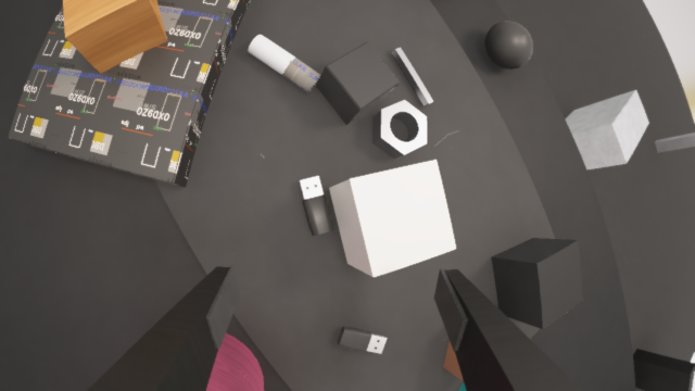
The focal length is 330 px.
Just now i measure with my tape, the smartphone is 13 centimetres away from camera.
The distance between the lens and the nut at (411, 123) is 21.6 centimetres.
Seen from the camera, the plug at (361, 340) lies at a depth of 19.8 centimetres.
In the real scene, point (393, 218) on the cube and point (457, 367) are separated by 13.1 centimetres, point to point.
